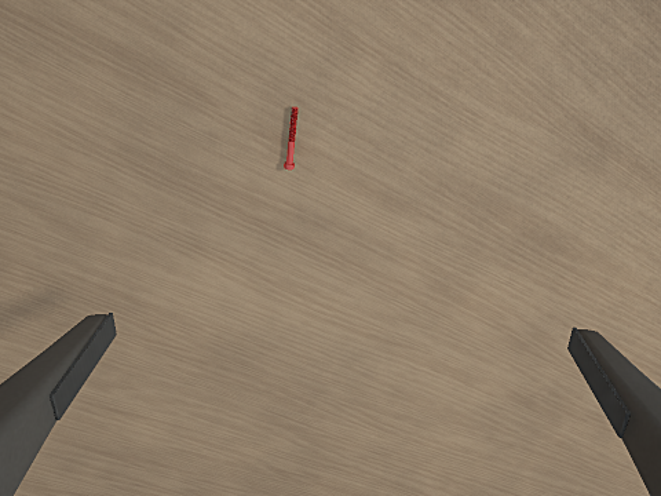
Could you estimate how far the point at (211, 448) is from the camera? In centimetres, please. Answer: 32.8 cm
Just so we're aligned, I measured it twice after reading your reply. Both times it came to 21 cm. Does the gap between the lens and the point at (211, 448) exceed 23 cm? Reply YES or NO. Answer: NO
